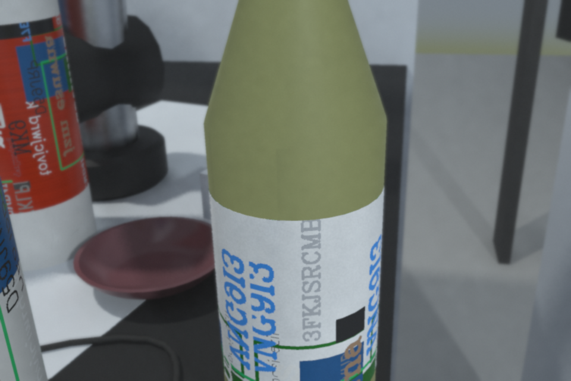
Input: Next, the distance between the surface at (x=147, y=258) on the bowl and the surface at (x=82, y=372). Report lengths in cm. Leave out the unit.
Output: 10.2
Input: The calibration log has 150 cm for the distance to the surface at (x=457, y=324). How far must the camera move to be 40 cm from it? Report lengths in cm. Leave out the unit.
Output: 110
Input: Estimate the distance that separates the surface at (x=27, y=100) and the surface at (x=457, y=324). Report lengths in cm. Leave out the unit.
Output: 134.9
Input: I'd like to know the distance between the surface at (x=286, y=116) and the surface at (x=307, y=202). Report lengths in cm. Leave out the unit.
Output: 2.6
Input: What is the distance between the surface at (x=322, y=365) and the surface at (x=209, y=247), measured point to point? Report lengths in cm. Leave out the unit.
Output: 18.7
